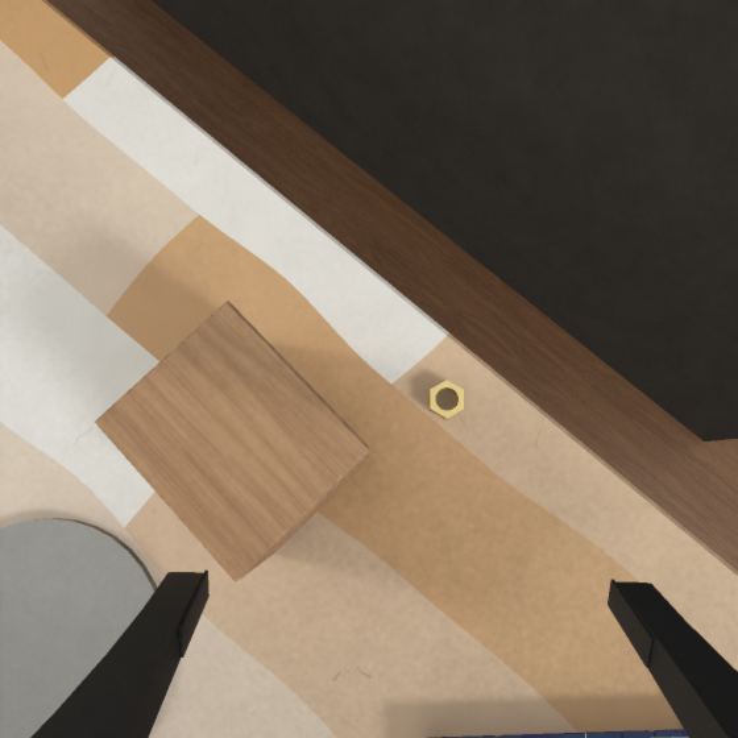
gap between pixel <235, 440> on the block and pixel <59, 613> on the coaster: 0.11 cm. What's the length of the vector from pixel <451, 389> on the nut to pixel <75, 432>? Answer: 0.149 m
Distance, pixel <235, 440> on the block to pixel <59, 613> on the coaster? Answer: 0.11 cm can't be right. It looks like about 0.112 m.
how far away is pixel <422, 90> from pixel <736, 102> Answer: 0.414 m
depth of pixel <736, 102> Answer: 0.481 m
